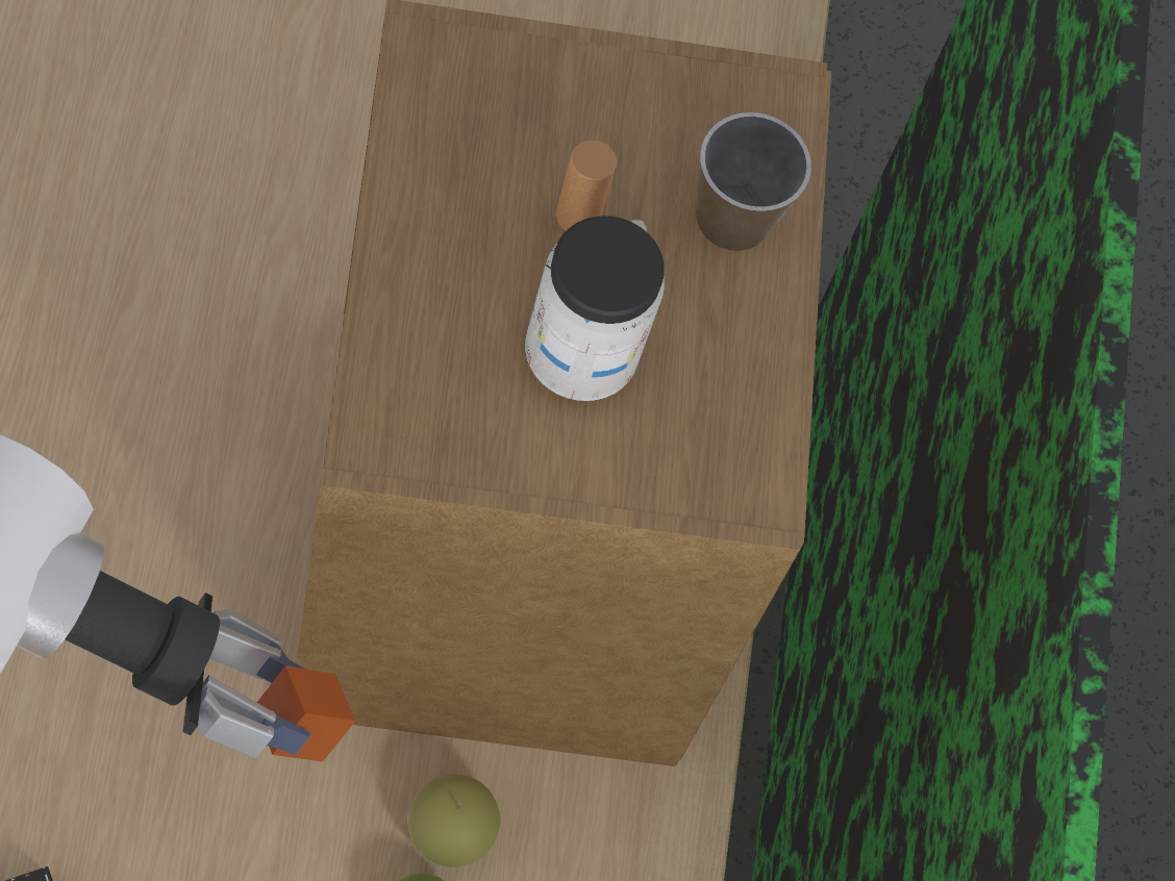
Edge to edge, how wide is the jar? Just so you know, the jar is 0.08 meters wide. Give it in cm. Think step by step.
Actual size: about 8.0 cm, as given
So the width is 8.0 cm.
